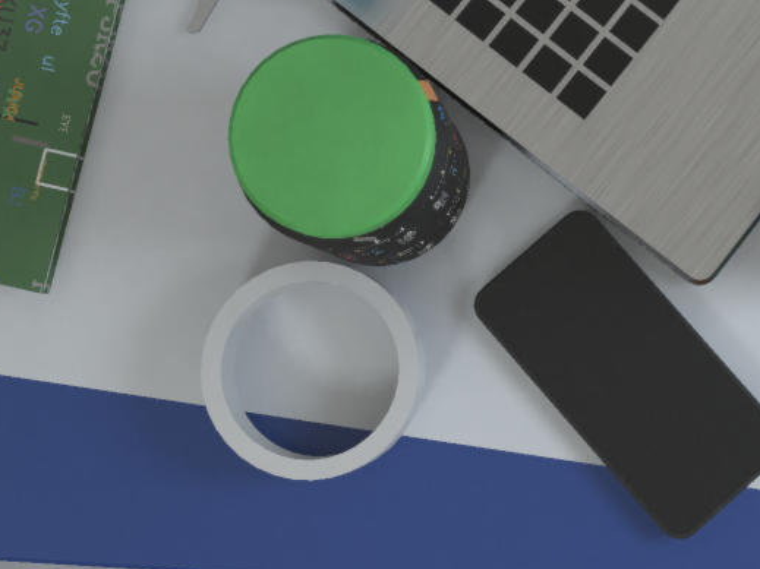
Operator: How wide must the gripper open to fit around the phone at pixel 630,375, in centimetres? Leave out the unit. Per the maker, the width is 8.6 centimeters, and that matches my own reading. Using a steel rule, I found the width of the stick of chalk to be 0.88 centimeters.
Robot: 8.6
